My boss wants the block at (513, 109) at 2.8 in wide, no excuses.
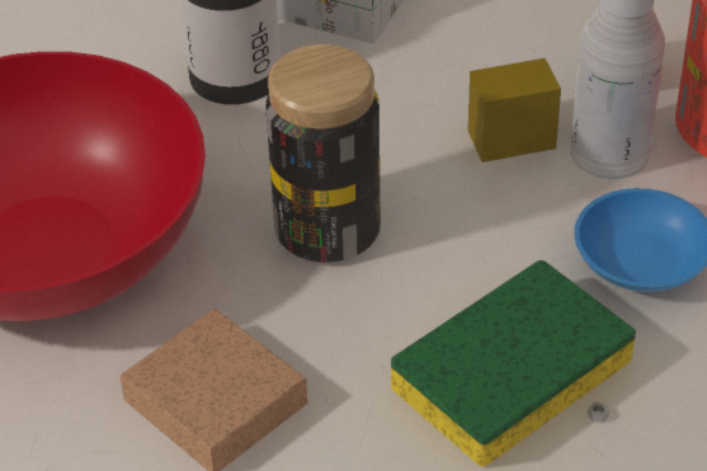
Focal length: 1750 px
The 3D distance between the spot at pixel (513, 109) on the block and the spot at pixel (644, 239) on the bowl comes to 4.4 in.
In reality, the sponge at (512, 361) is 3.1 in wide.
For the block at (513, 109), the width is 2.2 in.
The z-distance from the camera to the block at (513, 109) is 41 in.
